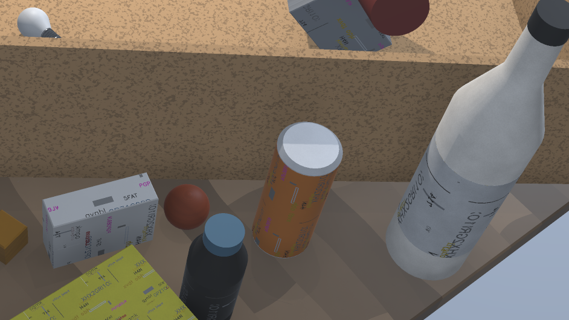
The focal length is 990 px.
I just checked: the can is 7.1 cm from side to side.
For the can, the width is 7.1 cm.
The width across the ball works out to 5.3 cm.
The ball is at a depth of 116.3 cm.
